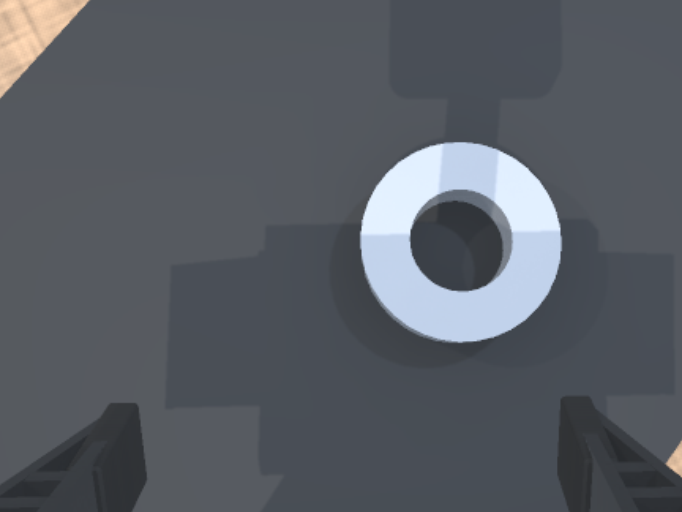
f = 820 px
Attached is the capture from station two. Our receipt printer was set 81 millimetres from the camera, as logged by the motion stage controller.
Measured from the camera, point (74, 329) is 272 millimetres away.
